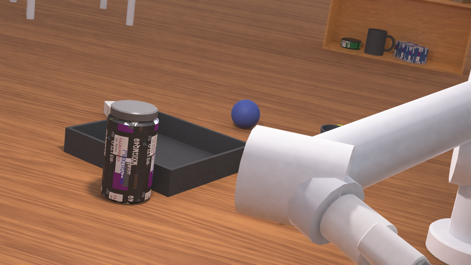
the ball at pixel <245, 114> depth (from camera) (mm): 1579
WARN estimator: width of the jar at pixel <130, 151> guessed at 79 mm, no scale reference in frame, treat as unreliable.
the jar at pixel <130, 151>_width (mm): 78
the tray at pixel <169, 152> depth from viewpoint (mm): 1377
